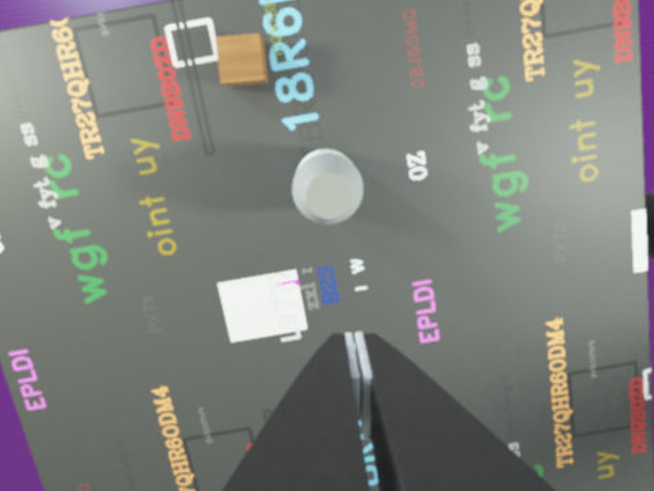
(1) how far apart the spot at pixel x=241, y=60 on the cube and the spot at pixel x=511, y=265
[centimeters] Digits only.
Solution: 29
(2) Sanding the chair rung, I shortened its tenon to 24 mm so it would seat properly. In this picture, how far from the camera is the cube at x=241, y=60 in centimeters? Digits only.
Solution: 38.3
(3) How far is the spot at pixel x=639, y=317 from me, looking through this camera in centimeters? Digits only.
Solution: 47.3
